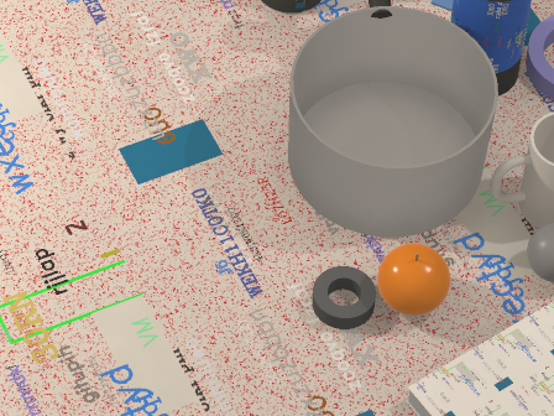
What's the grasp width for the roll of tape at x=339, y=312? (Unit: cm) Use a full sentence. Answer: The physical width of the roll of tape at x=339, y=312 comes out to 6 cm.
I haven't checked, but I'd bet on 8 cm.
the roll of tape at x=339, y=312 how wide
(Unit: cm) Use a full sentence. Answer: For the roll of tape at x=339, y=312, the width is 6 cm.
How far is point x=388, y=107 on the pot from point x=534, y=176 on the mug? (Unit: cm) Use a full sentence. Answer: The vector from point x=388, y=107 on the pot to point x=534, y=176 on the mug has a length of 20 cm.
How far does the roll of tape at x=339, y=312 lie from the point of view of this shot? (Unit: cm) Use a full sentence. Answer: Seen from the camera, the roll of tape at x=339, y=312 lies at a depth of 253 cm.
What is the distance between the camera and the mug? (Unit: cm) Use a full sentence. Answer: The camera sees the mug at a depth of 257 cm.
